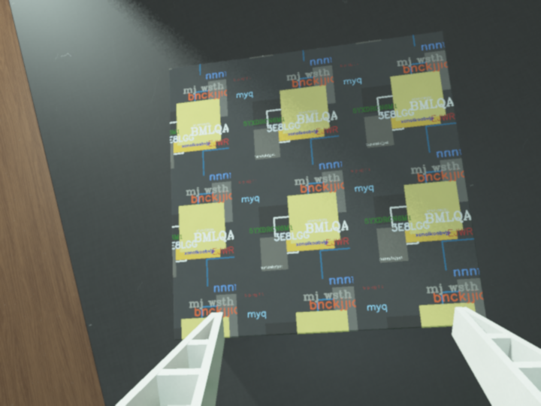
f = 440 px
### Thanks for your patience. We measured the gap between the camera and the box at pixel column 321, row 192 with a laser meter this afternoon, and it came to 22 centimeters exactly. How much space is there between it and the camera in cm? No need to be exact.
The camera is 22 centimeters from the box at pixel column 321, row 192.

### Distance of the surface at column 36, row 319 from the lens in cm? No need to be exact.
84 centimeters.

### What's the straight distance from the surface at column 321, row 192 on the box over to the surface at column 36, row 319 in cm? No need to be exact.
82 centimeters

